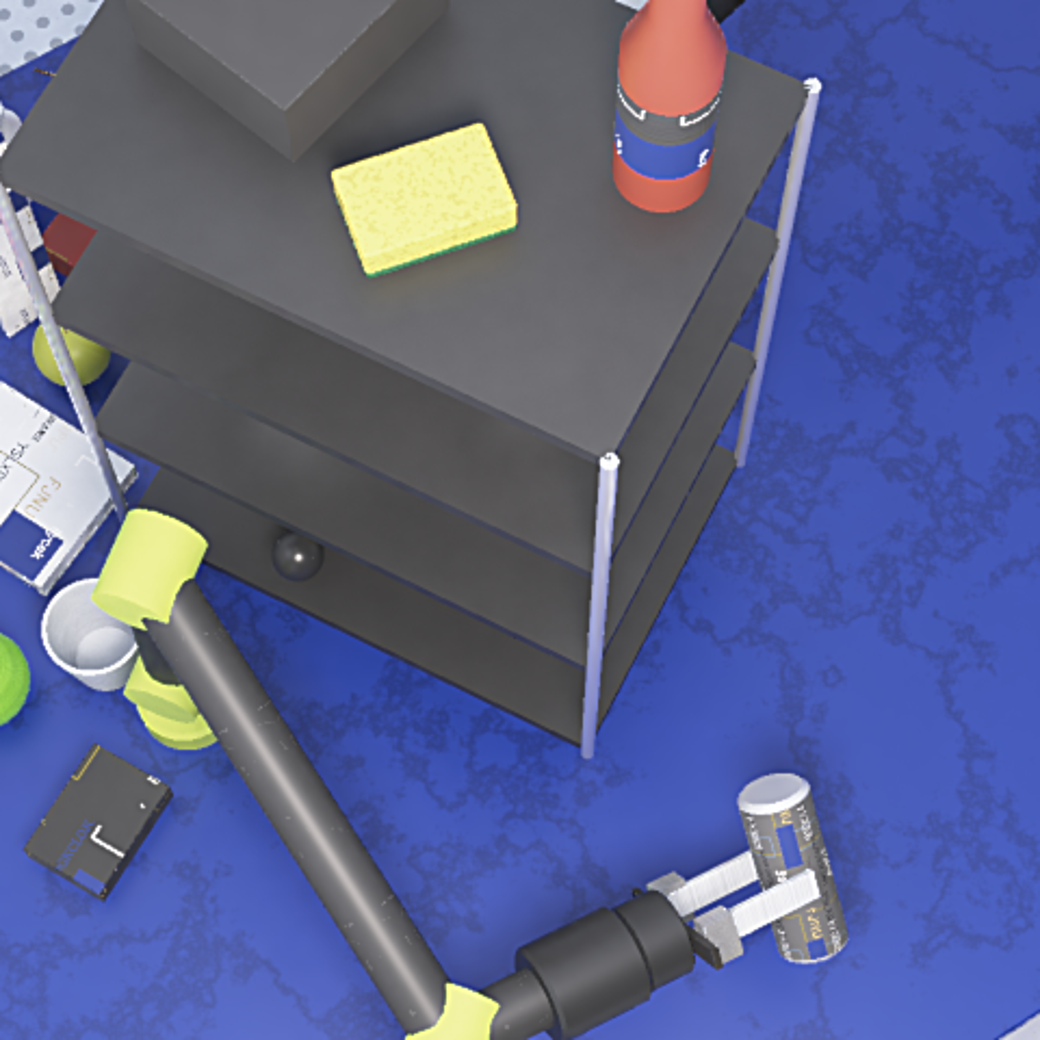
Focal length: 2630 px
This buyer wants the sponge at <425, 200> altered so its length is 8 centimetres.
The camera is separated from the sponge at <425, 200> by 156 centimetres.
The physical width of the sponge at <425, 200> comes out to 7 centimetres.
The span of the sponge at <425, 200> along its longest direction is 10 centimetres.
